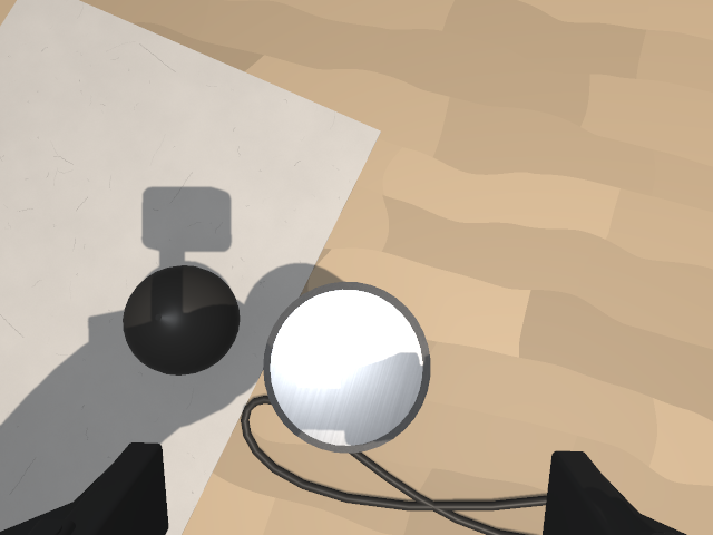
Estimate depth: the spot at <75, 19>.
13.6 inches
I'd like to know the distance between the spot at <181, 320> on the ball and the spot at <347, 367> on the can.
4.1 inches
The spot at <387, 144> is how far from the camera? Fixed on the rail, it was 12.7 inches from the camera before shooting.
12.7 inches
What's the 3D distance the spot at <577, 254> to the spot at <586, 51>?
6 inches
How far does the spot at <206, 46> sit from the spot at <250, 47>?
1.3 inches
